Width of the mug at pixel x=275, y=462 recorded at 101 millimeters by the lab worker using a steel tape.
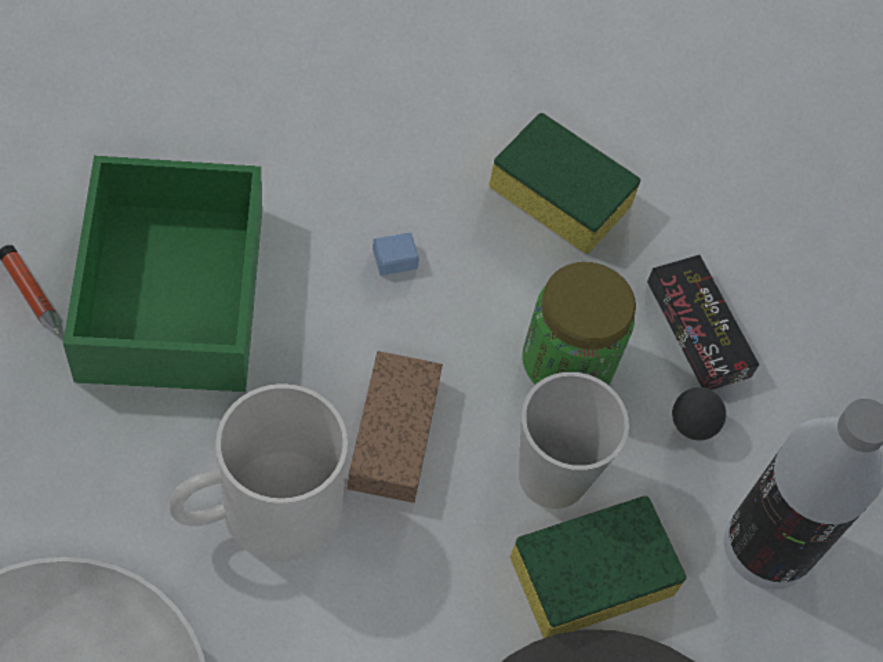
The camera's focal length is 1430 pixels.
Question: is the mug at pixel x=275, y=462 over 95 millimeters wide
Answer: Yep

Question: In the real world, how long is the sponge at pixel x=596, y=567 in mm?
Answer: 119 millimeters

